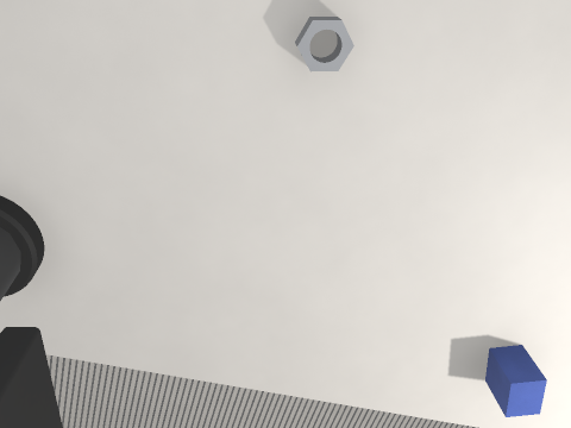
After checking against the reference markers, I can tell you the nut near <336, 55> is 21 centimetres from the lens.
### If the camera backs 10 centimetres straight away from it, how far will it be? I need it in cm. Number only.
31

